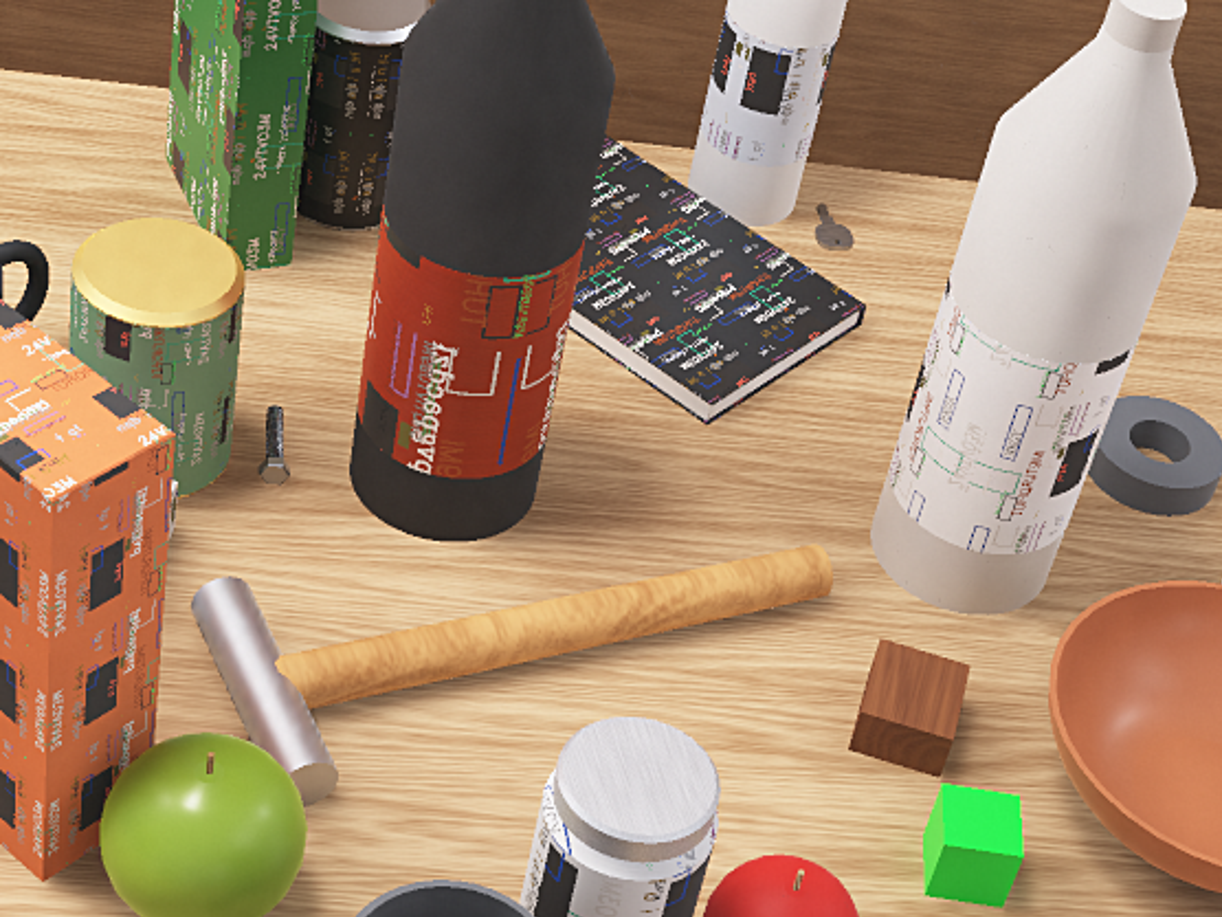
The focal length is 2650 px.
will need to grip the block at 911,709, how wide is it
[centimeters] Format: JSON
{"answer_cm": 4.2}
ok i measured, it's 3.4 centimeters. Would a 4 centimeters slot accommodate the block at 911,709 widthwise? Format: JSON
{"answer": true}
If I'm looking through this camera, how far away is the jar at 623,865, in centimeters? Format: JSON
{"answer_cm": 77.6}
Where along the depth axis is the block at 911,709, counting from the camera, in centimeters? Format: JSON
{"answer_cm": 93.6}
